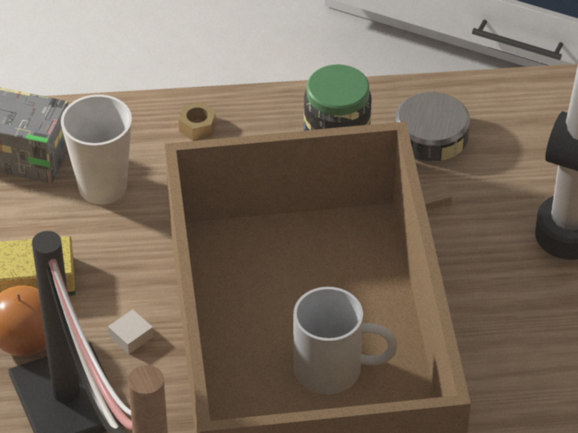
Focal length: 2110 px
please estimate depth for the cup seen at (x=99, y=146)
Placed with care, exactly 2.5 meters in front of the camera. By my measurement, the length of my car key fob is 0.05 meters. 2.5 meters.
